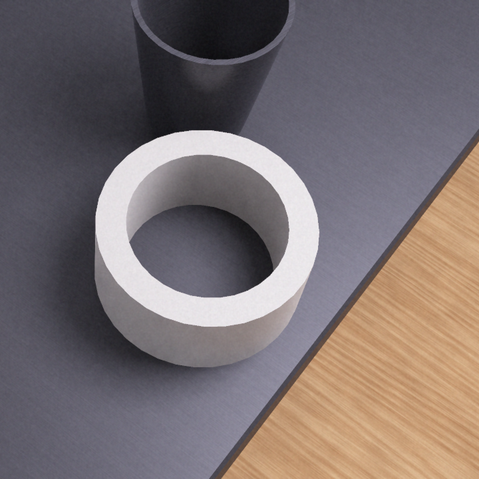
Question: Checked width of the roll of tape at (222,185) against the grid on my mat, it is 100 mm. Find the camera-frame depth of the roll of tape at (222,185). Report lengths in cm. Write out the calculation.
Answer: Physical size ≈ 10.0 cm (given)
Edge pixels: (95, 246), (317, 251)
Size in pixels = √((317 − 95)² + (251 − 246)²) = 222 px
Focal length ≈ 1110 px
Depth = focal length × physical size / size in pixels = 1110 × 10.0 / 222 = 50.0 cm
